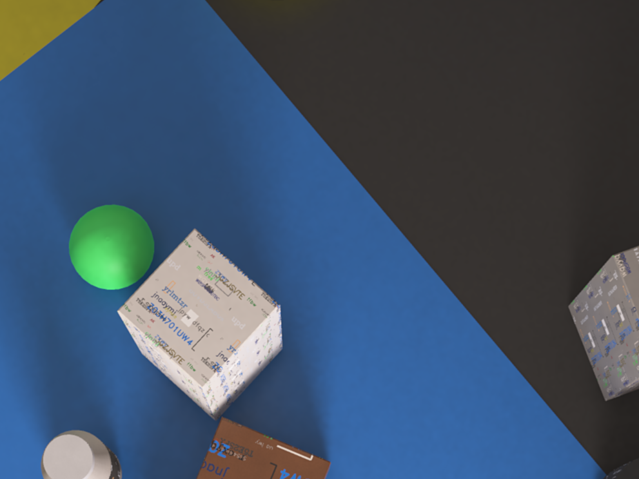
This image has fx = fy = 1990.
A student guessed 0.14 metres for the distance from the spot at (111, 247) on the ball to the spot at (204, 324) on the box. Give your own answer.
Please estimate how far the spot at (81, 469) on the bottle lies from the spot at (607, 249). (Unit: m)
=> 0.399
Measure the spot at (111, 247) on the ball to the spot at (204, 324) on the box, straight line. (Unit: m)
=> 0.167
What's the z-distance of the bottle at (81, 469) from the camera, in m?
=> 1.201
